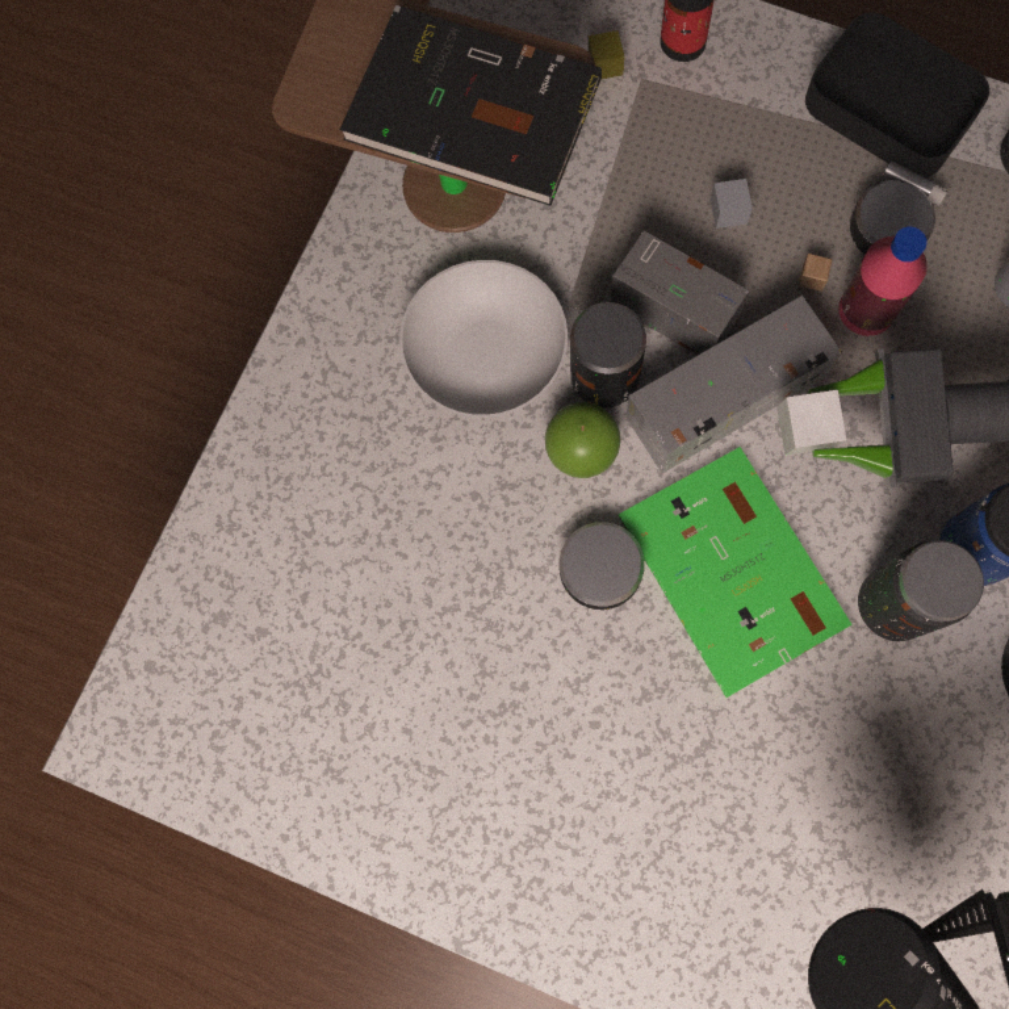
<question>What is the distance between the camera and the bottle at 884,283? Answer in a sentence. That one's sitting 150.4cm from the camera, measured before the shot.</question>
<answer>The depth of the bottle at 884,283 is 150.4cm.</answer>
